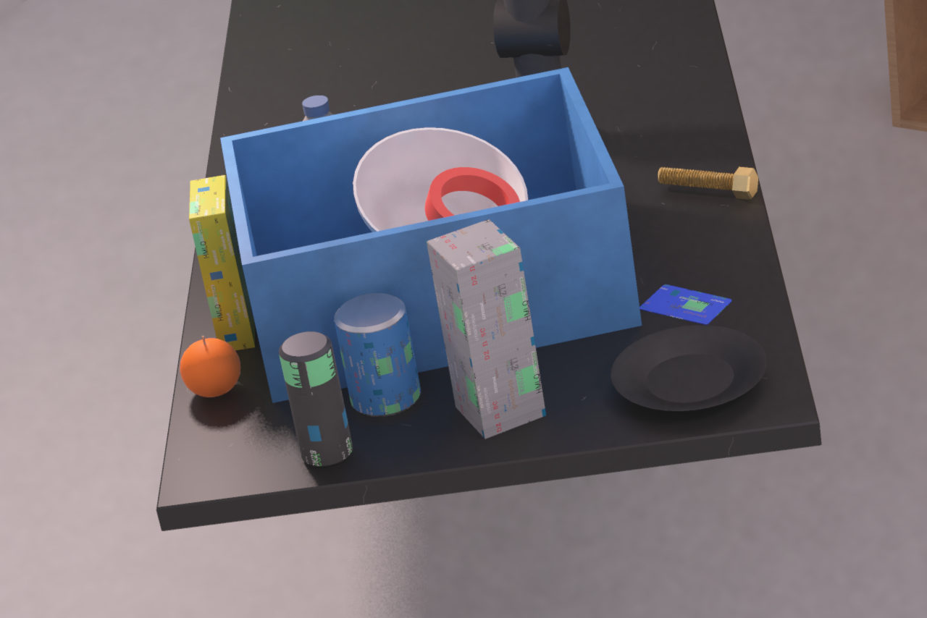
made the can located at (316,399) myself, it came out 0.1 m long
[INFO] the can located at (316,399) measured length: 0.1 m
